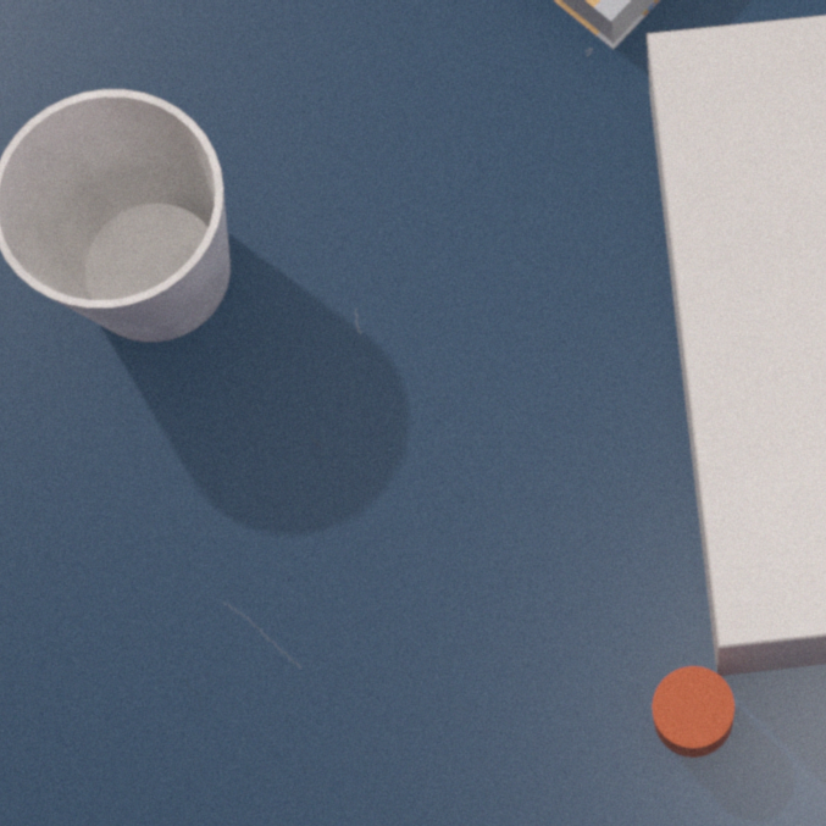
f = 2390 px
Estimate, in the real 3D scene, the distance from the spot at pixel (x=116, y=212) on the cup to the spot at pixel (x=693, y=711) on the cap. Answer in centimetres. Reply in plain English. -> Approximately 32.8 centimetres.
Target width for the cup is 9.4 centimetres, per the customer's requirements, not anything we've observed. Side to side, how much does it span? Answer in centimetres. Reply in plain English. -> Looks like 9.7 centimetres.
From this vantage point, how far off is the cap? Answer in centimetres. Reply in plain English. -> I'd say 93.9 centimetres.
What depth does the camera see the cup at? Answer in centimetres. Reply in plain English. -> 101.4 centimetres.
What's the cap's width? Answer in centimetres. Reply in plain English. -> The cap: about 3.2 centimetres.
